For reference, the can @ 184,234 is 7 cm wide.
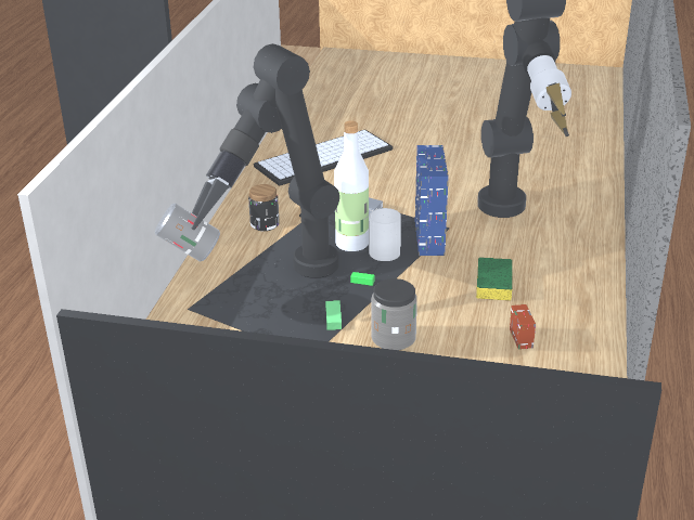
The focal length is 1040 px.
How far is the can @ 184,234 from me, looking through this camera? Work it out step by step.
True size ≈ 7.0 cm, as given
Edge pixels: (178, 248), (196, 218)
Size in the image = √((196 - 178)² + (248 - 218)²) = 35 px
Distance = focal length × true size / size in the image = 1040 × 7.0 / 35 = 208.0 cm
